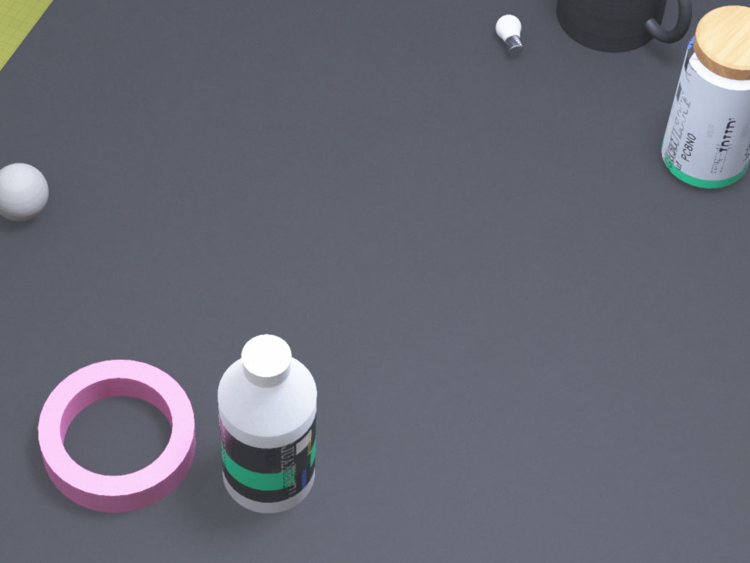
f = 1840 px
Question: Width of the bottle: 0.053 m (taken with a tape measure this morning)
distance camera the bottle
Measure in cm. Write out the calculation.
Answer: Actual size = 5.3 cm (as stated)
Opposite edges: (219, 424), (315, 424)
Size in pixels = 315 - 219 = 96 px
Distance from the camera = focal length * actual size / size in pixels = 1840 * 5.3 / 96 = 101.6 cm
